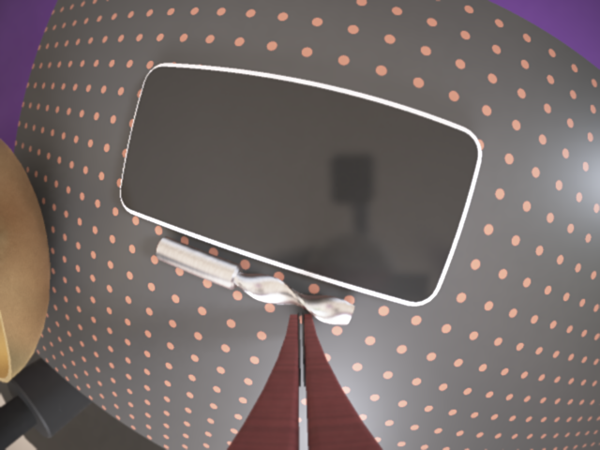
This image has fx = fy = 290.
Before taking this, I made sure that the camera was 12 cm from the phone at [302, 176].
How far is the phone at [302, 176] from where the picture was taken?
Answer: 12 cm
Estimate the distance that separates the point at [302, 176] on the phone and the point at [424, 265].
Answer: 6.5 cm
